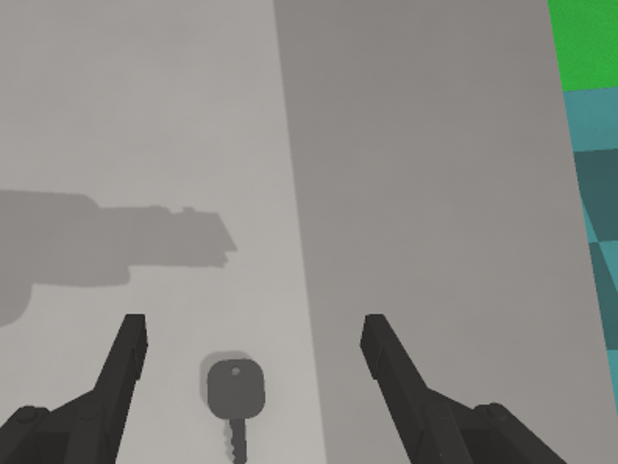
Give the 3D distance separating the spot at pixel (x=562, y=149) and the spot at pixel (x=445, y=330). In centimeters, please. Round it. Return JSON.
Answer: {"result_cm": 12}
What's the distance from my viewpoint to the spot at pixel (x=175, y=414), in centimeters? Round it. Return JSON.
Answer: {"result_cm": 19}
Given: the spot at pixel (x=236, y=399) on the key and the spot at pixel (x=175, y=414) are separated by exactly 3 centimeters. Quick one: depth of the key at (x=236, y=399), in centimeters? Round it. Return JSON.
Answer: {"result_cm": 20}
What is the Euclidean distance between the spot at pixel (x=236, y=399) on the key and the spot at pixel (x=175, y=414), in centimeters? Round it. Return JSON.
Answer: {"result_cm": 3}
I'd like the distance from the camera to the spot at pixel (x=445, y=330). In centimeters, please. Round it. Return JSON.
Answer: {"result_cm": 22}
